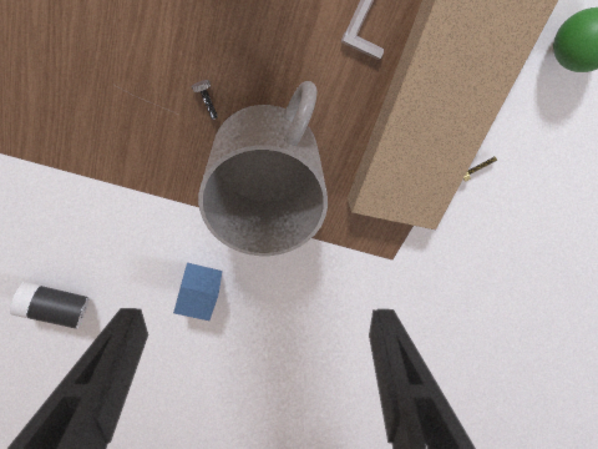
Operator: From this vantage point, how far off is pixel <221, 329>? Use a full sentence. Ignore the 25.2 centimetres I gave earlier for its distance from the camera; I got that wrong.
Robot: The distance from the camera to pixel <221, 329> is 48.1 centimetres.
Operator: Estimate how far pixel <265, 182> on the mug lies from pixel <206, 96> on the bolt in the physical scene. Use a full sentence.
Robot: Pixel <206, 96> on the bolt and pixel <265, 182> on the mug are 8.9 centimetres apart.
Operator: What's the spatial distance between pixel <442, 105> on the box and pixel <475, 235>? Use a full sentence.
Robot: As the crow flies, pixel <442, 105> on the box to pixel <475, 235> is 15.8 centimetres.
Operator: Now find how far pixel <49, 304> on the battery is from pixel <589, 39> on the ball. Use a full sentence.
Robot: Measured point to point, pixel <589, 39> on the ball and pixel <49, 304> on the battery are 49.7 centimetres apart.
